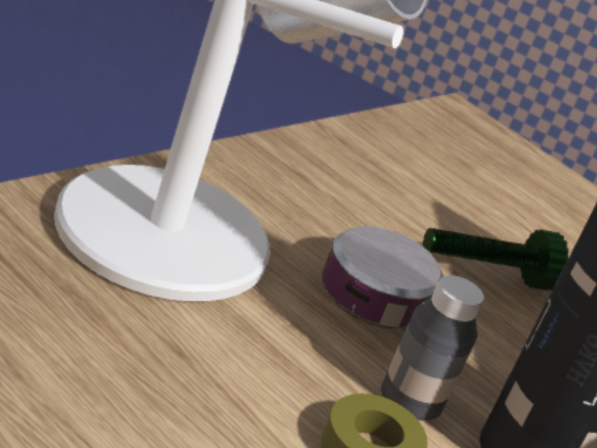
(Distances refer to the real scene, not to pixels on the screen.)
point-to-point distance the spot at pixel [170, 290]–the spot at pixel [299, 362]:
0.096 metres
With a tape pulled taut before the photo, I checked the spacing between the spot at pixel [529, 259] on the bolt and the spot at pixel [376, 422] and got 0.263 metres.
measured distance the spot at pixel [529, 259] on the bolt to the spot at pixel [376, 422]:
0.263 metres
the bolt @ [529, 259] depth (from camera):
0.925 metres
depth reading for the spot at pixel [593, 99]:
3.394 metres
